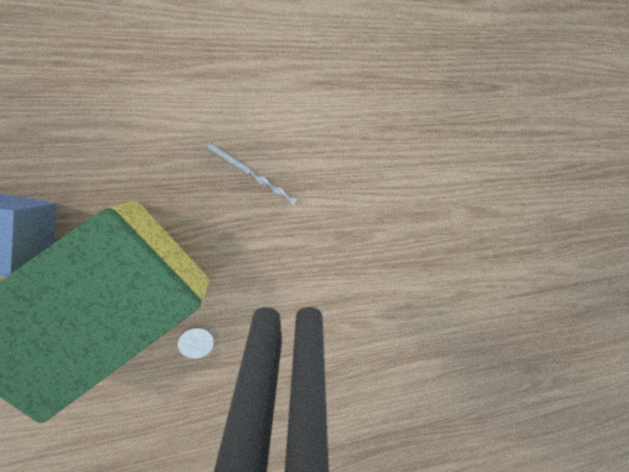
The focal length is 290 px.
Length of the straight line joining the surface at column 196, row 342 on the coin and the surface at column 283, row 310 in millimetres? roughly 57mm
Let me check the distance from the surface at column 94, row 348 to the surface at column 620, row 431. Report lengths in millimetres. roughly 481mm
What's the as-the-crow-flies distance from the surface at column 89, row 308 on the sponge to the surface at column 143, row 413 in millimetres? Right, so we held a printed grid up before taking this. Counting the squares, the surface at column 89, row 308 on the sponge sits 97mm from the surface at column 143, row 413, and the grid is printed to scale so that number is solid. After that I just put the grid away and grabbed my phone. 97mm
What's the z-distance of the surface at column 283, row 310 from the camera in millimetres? roughly 189mm
